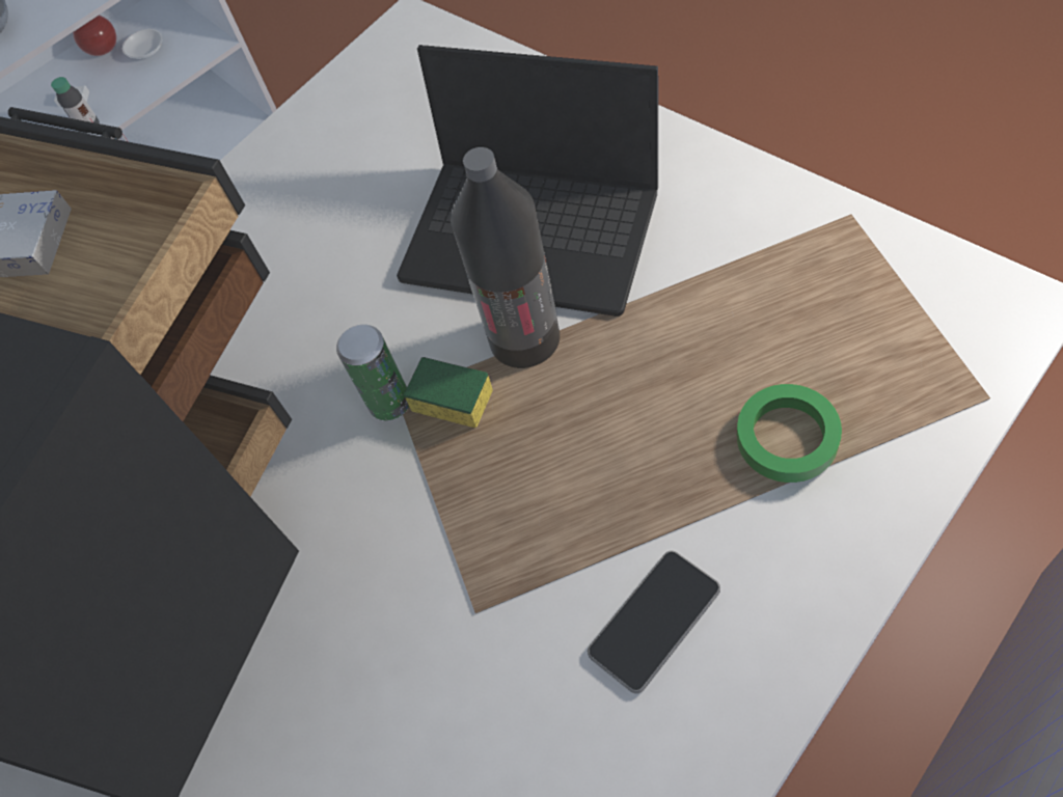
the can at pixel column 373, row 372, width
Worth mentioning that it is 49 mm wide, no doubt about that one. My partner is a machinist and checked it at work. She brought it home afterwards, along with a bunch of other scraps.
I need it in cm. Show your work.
Actual span = 4.9 cm (from the question)
There's nothing to calculate: the width is 4.9 cm.
